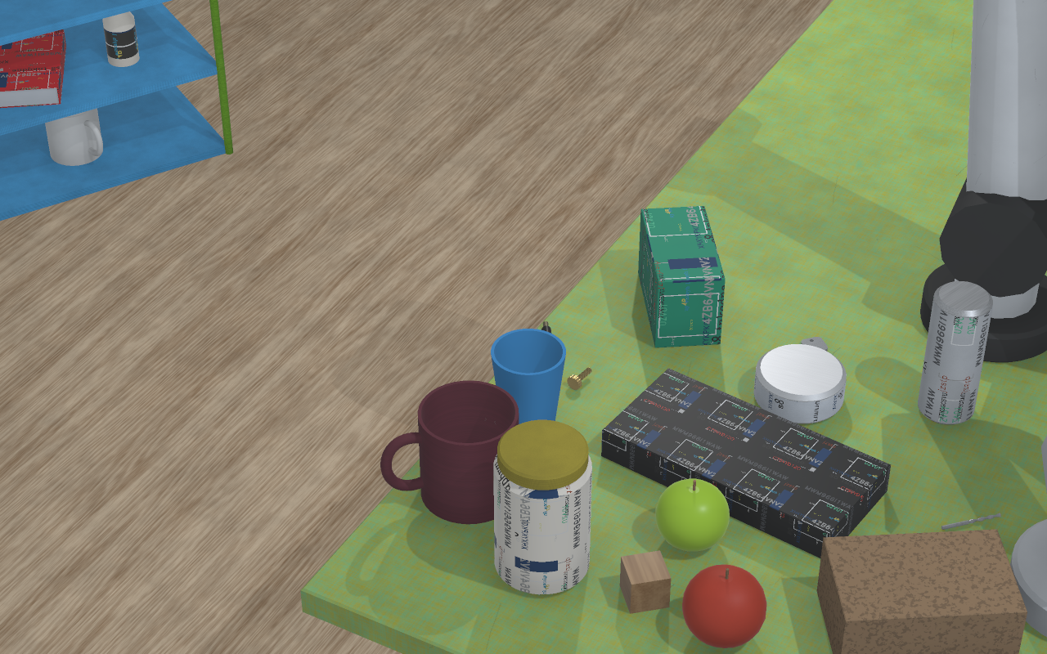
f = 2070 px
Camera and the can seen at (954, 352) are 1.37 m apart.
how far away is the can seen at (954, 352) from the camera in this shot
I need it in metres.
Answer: 1.37 m
